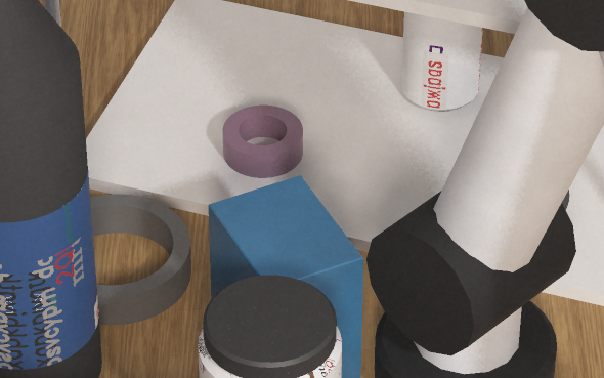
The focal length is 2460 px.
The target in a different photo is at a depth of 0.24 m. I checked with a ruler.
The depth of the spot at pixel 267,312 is 1.36 m.
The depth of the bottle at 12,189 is 1.36 m.
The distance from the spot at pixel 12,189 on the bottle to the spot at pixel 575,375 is 0.37 m.
